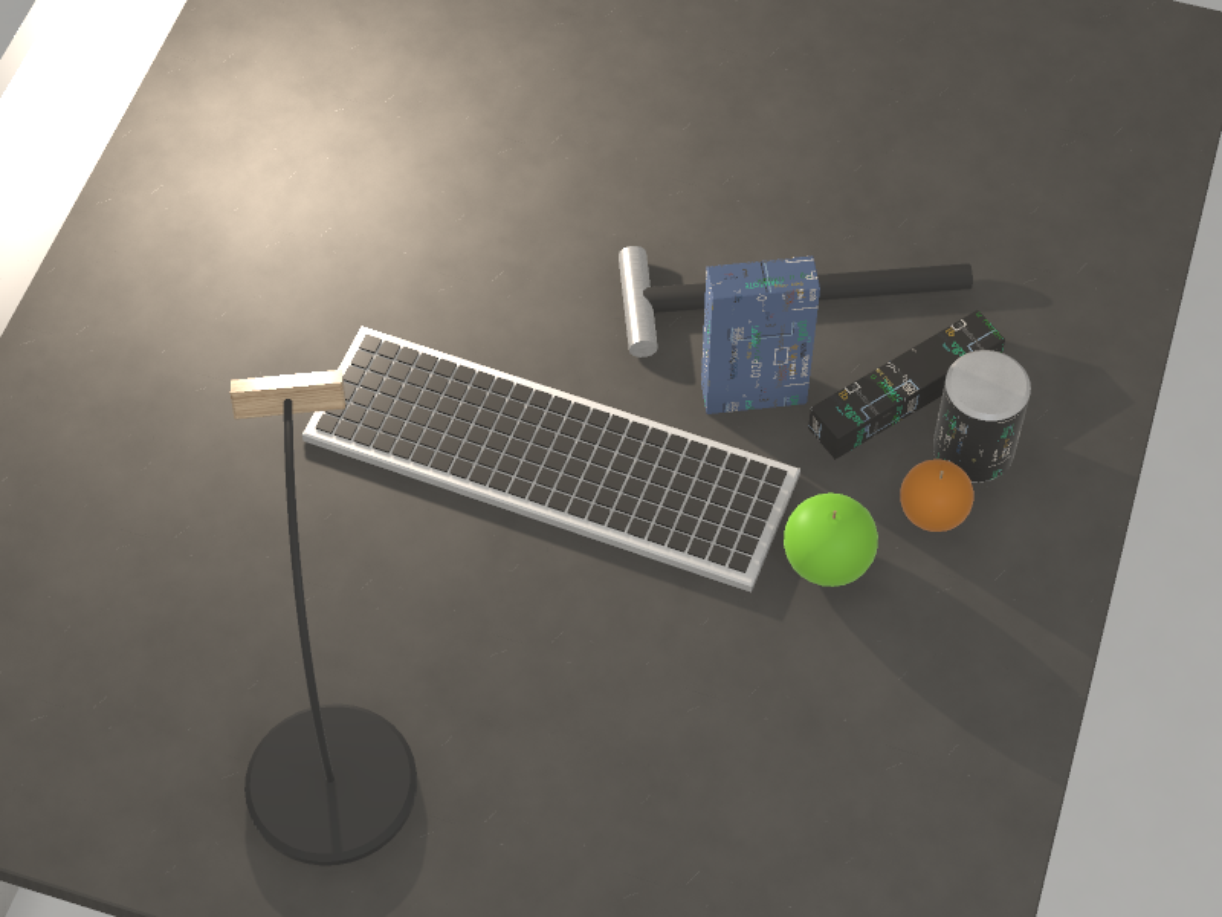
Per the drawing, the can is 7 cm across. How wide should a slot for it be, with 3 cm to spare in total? 10 cm
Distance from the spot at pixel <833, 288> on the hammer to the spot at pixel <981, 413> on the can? 24 cm
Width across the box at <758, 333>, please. 10 cm
